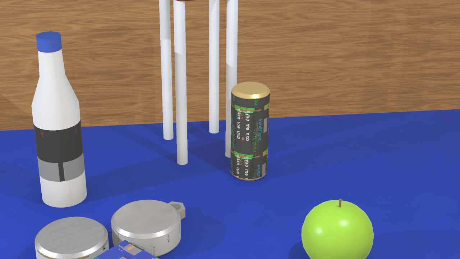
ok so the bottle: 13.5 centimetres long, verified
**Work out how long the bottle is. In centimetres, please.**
13.5 centimetres

